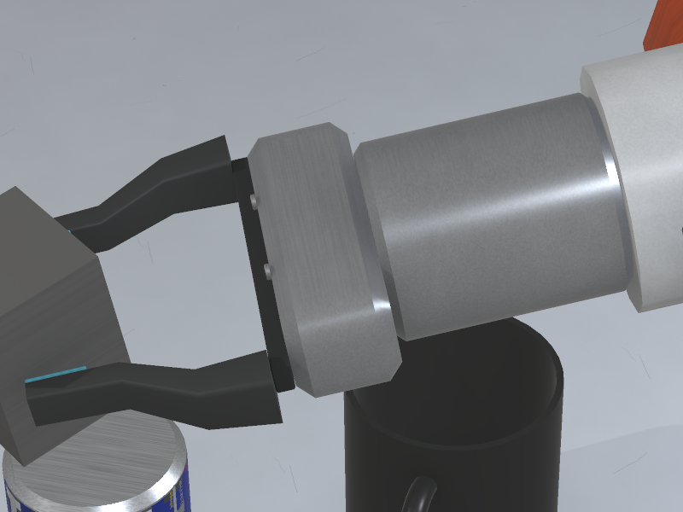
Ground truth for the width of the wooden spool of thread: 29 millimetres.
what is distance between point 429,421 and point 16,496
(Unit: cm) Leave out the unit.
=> 20.9
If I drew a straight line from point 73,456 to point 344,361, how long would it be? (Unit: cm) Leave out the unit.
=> 29.3
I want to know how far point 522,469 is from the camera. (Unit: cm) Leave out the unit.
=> 109
